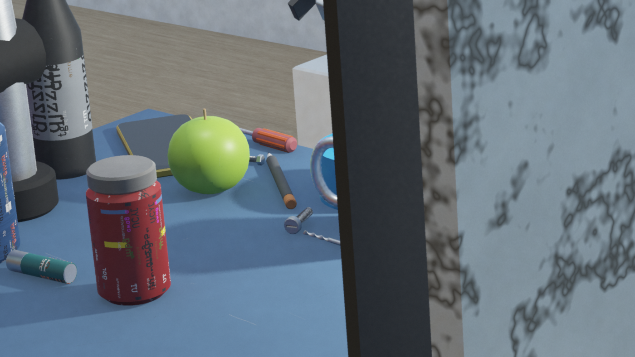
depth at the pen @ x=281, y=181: 1769 mm.
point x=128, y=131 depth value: 1945 mm.
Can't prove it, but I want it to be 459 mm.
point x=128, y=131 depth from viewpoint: 1945 mm.
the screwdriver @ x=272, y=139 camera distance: 1879 mm.
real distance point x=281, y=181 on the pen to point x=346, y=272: 802 mm.
